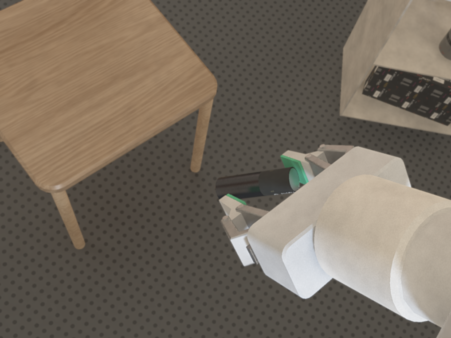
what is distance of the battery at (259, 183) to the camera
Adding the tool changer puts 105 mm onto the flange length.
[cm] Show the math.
Physical span ~ 2.0 cm
Edge pixels: (255, 172), (258, 196)
Span in the image = sqrt((258 - 255)**2 + (196 - 172)**2) = 24 px
Focal length ~ 600 px
Depth = focal length * physical span / span in the image = 600 * 2.0 / 24 = 50.0 cm
